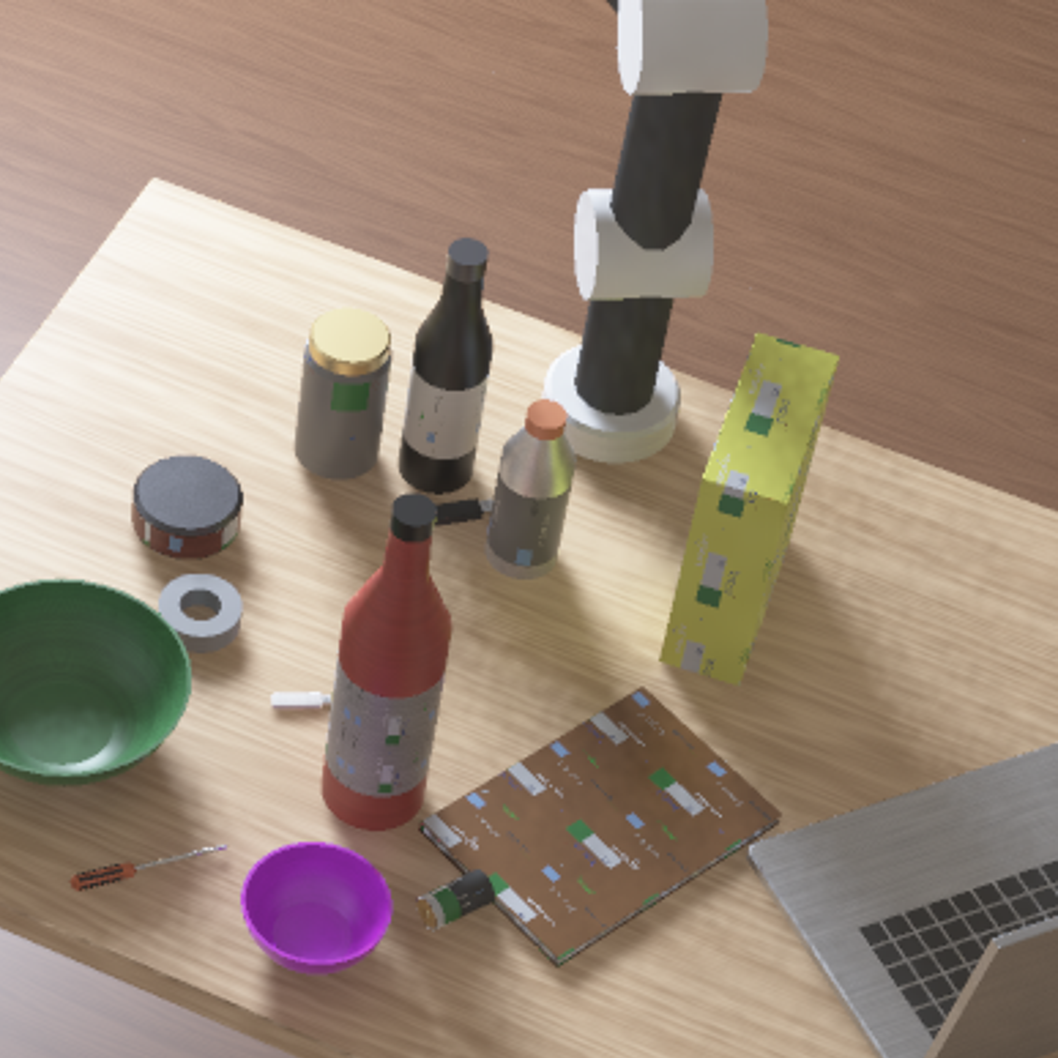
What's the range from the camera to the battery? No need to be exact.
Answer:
2.5 meters
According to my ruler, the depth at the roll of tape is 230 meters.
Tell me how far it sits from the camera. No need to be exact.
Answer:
About 2.7 meters, going by the photo. Is 230 meters a typo?
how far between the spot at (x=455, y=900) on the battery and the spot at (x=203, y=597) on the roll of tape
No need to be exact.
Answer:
0.3 meters
